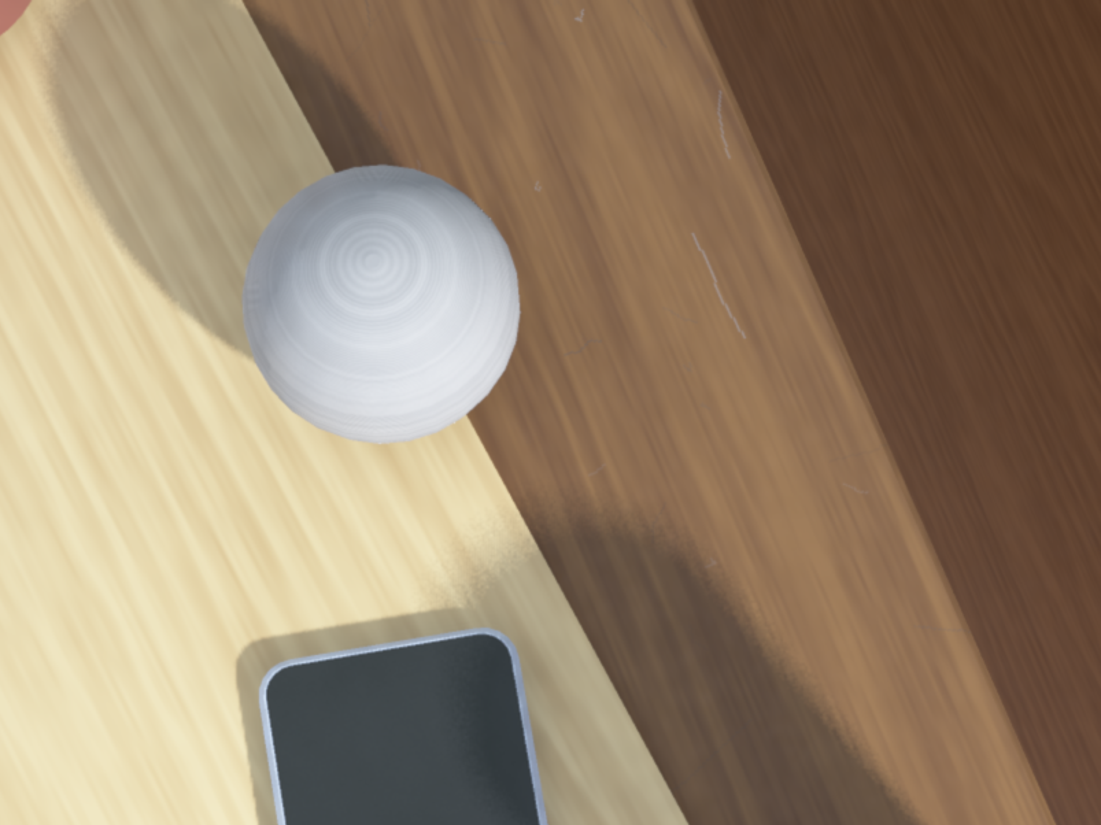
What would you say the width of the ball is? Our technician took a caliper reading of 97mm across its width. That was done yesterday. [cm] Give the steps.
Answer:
Real span = 9.7 cm, as given
There's nothing to calculate: the width is 9.7 cm.
